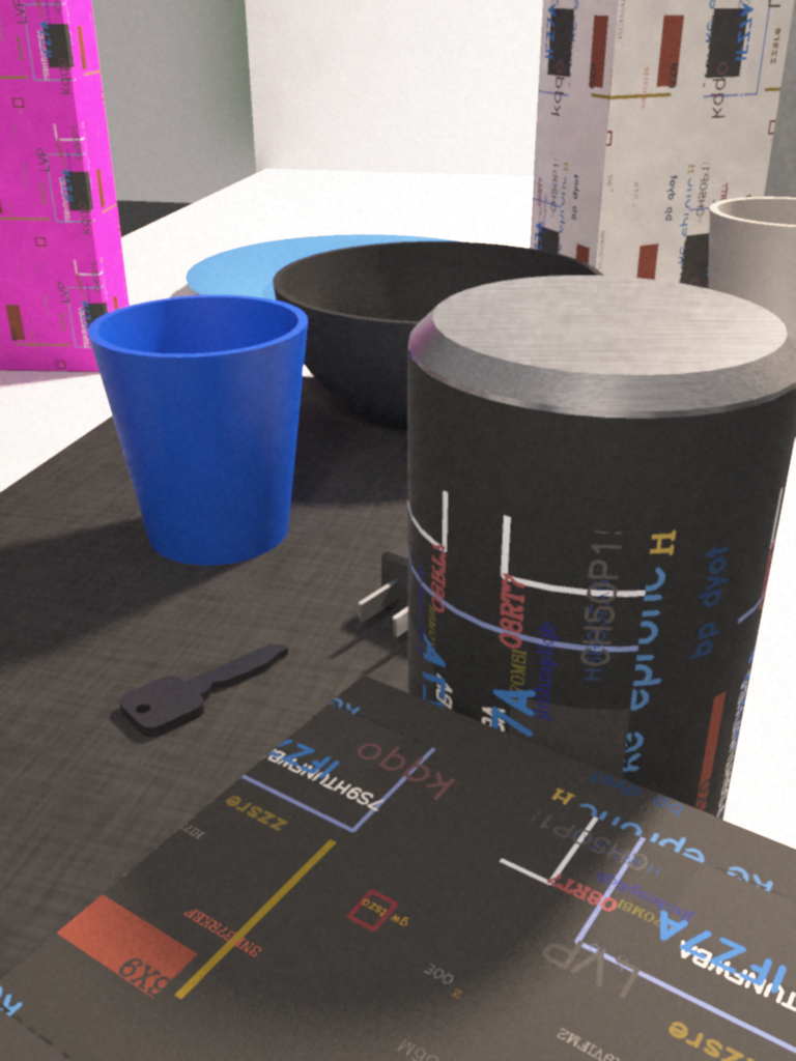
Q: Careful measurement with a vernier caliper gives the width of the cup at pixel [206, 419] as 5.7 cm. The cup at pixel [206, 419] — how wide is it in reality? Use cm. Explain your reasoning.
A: Real size ≈ 5.7 cm (as stated)
Answer: 5.7 cm
